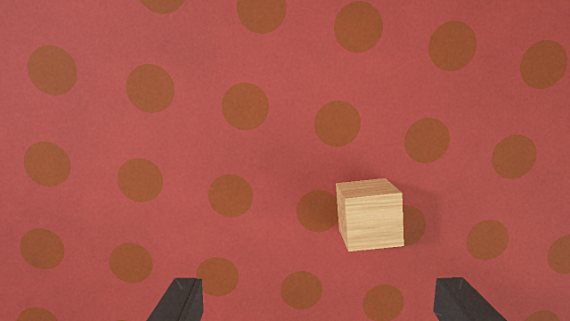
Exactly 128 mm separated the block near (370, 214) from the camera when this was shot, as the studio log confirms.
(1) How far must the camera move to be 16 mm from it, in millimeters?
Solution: 112 mm
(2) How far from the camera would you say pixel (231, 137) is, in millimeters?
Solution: 142 mm
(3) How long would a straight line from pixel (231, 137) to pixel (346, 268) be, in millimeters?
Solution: 73 mm
